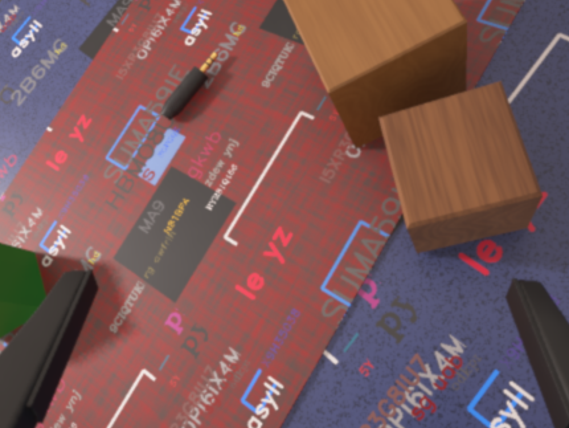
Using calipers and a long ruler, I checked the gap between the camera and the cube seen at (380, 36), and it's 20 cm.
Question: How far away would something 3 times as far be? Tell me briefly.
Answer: It works out to 60 cm.

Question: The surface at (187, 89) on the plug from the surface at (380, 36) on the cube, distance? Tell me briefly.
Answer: It comes to 12.8 cm.

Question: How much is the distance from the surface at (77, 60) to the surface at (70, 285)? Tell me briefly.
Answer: Straight line: 26.9 cm.

